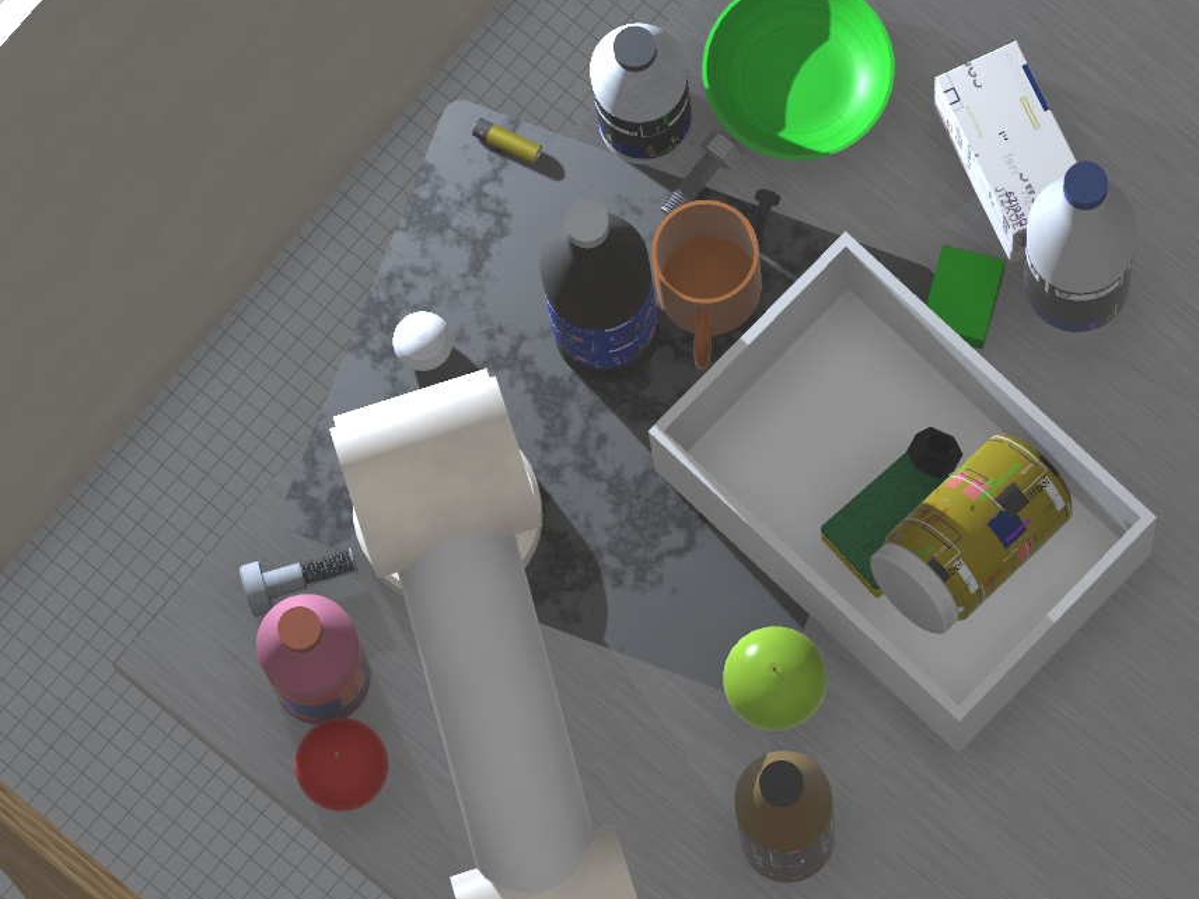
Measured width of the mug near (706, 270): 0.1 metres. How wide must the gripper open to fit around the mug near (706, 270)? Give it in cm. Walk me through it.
Physical span ≈ 10.0 cm (as stated)
There's nothing to calculate: the width is 10.0 cm.
